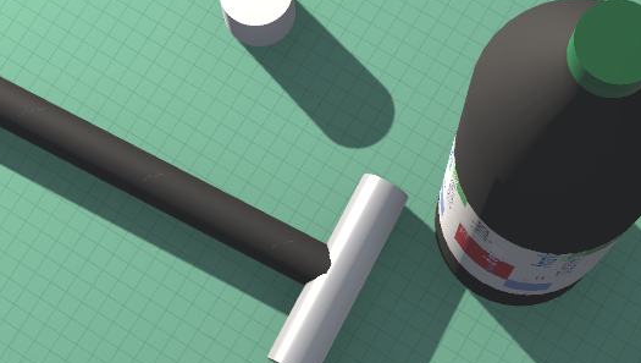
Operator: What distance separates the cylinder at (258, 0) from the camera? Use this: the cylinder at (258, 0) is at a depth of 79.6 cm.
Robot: 79.6 cm
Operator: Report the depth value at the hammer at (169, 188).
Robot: ~78.4 cm
